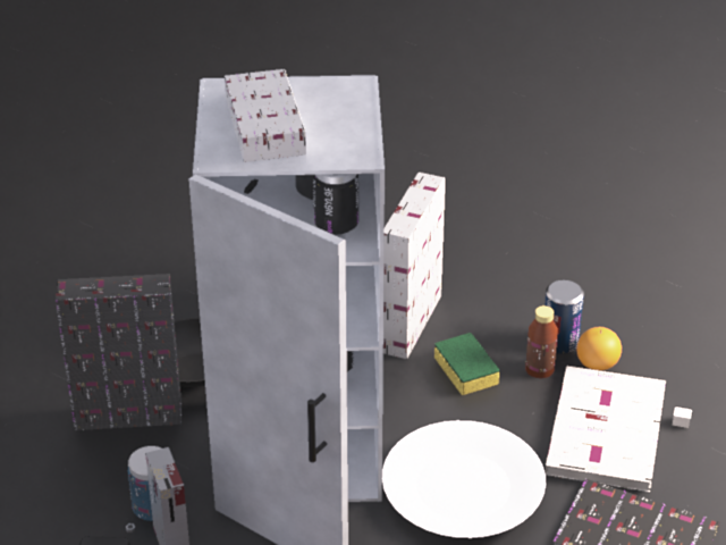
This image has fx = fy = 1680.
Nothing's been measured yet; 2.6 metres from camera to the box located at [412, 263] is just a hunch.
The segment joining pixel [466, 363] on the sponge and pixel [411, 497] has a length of 0.3 metres.
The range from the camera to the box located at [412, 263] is 2.9 metres.
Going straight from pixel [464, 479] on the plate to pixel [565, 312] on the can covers 0.4 metres.
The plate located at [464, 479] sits 2.7 metres from the camera.
